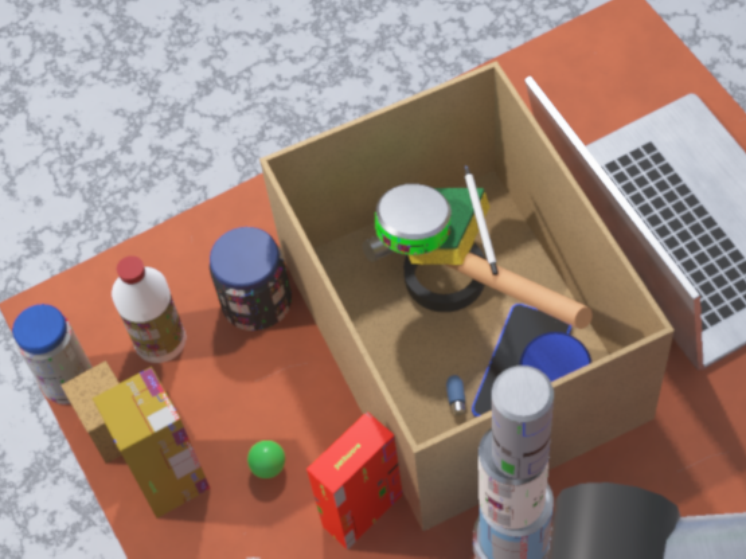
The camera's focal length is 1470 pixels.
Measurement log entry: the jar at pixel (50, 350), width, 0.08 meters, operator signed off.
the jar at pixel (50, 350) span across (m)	0.08
